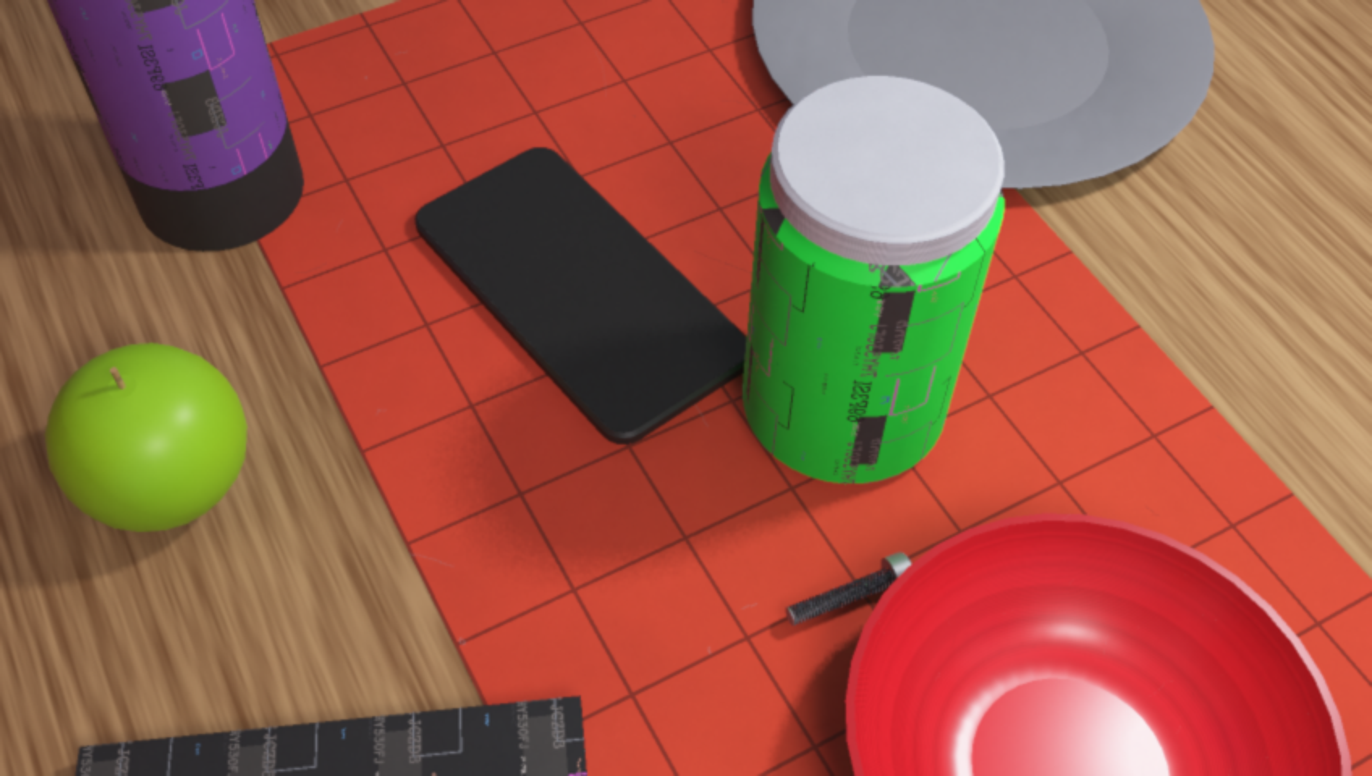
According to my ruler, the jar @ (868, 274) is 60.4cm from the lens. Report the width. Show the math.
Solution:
Depth ≈ 60.4 cm (from the question)
Edges: (754, 248), (974, 309)
Apparent size = √((974 − 754)² + (309 − 248)²) = 228 px
Focal length ≈ 1450 px
Physical size = depth × apparent size / focal length = 60.4 × 228 / 1450 = 9.5 cm
